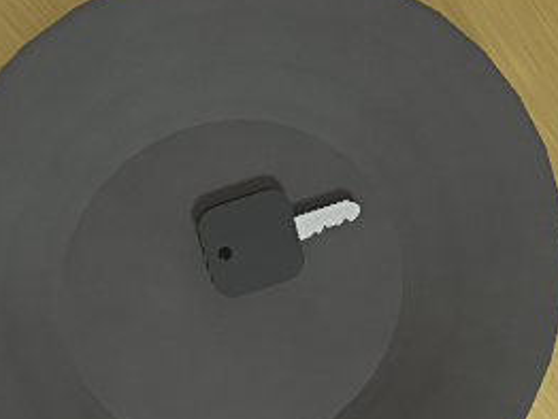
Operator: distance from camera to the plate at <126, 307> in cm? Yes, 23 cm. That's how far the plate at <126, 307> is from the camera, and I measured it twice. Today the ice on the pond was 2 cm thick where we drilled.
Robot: 23 cm.
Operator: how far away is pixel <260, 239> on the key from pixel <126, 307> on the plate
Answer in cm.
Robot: 4.3 cm.
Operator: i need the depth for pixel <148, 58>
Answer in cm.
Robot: 21.1 cm.
